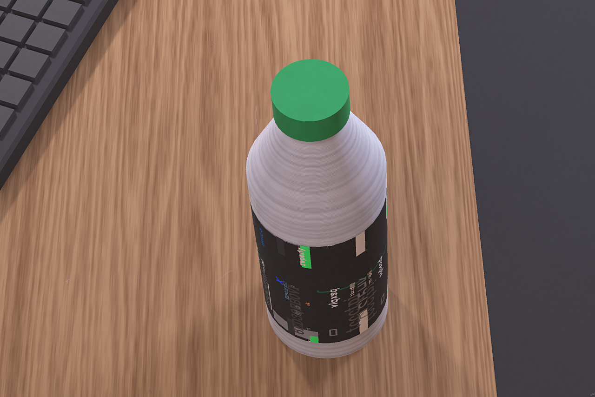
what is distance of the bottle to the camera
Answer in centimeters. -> That's 56.3 cm.
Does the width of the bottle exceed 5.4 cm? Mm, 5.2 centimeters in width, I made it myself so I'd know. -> Nope.
